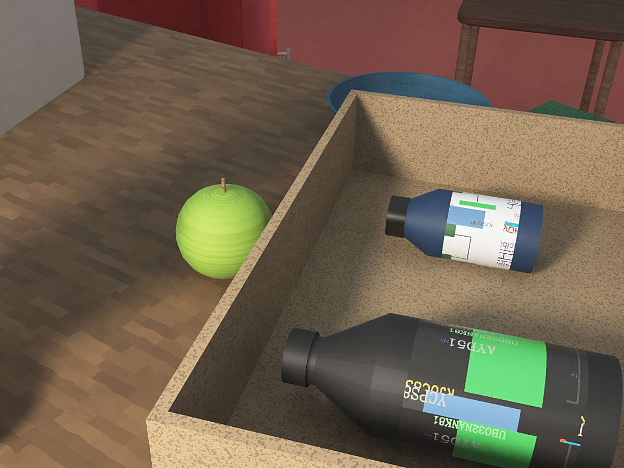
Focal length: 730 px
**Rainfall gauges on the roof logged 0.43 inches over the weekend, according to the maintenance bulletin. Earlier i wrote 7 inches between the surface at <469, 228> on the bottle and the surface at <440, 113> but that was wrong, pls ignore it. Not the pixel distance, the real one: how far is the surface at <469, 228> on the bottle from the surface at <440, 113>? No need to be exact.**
5 inches

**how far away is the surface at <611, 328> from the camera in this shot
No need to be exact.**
18 inches

